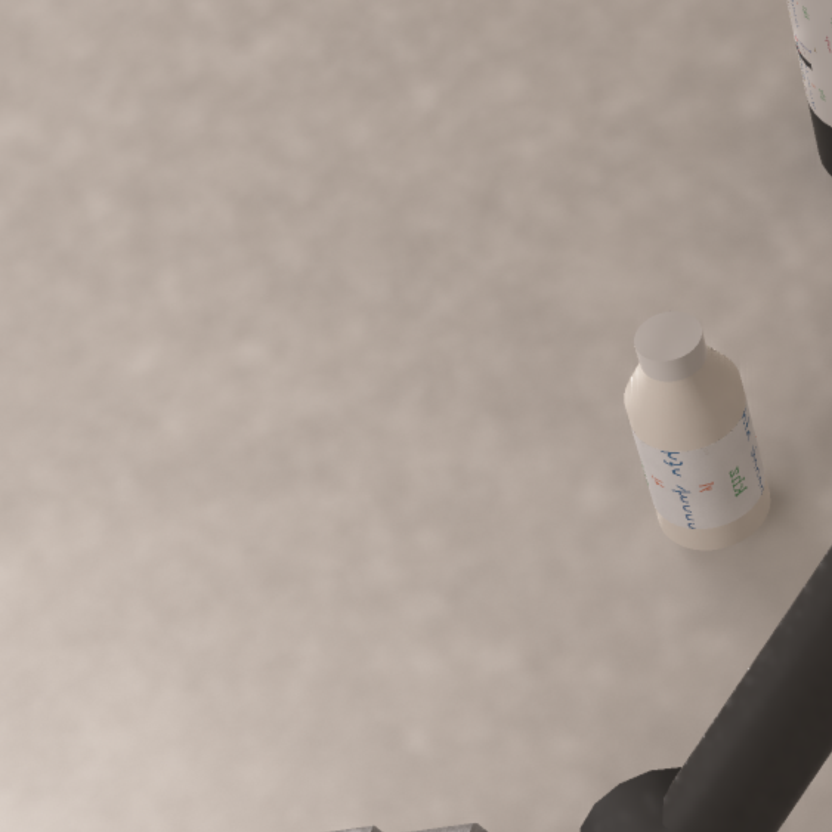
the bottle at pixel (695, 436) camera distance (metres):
1.3
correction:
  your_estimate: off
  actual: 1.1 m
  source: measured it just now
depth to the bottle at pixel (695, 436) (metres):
1.1
